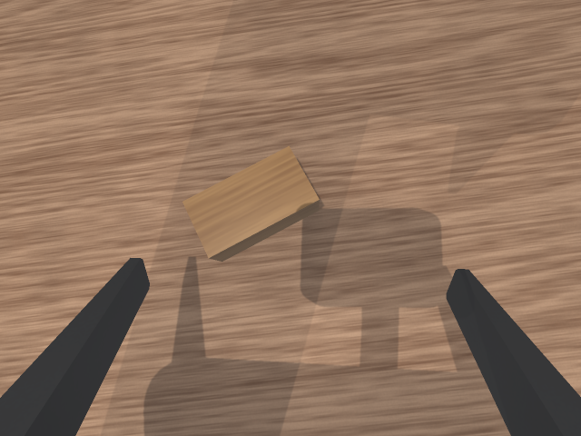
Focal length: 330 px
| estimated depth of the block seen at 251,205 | 14 centimeters. |
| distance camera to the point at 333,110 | 17 centimeters. |
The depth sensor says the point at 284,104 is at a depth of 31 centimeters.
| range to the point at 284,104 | 31 centimeters. |
